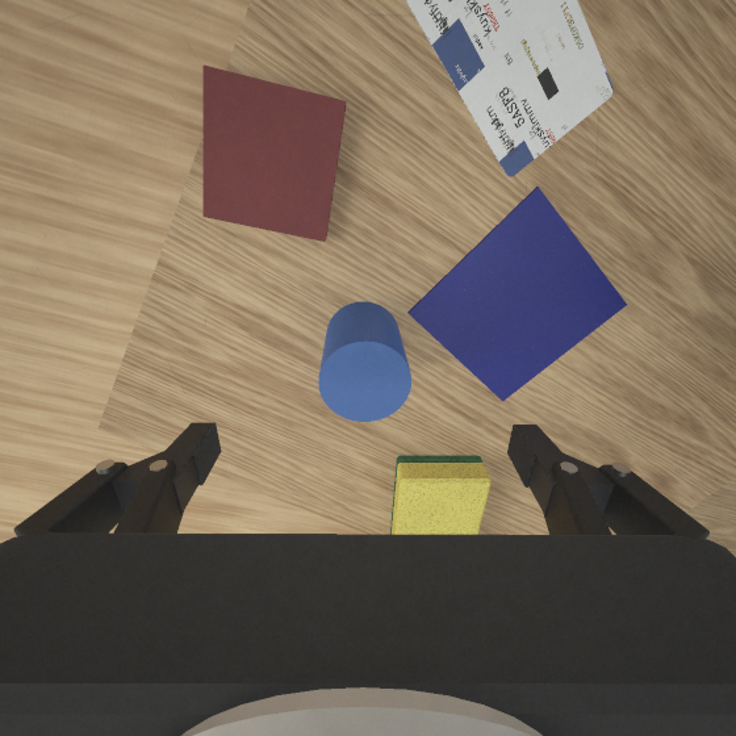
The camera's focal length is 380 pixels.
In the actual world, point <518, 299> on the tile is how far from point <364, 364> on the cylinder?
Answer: About 10.2 cm
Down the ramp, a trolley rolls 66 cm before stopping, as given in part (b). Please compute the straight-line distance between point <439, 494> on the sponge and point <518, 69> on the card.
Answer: About 23 cm
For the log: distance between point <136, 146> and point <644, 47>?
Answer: About 22.8 cm
